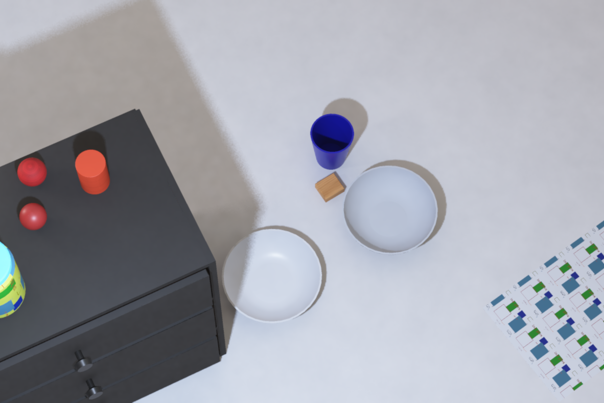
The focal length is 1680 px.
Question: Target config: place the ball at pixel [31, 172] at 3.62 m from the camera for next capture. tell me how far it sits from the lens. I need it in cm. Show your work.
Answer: Real span ≈ 4.2 cm
Endpoints: (21, 161), (42, 181)
Span in pixels = √((42 − 21)² + (181 − 161)²) = 29 px
Distance from the camera = focal length × real span ÷ span in pixels = 1680 × 4.2 ÷ 29 = 243.3 cm
